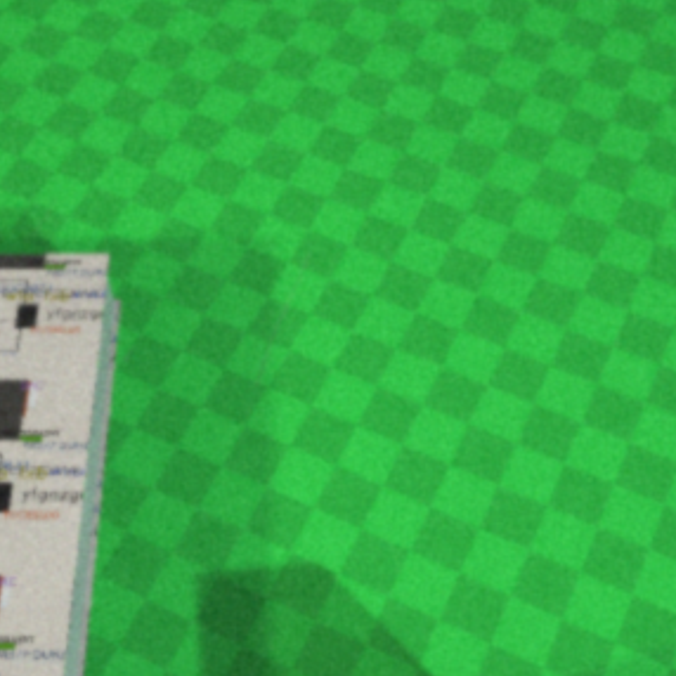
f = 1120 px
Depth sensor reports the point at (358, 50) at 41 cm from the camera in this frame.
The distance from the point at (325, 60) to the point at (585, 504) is 19 cm.
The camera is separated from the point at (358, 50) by 41 cm.
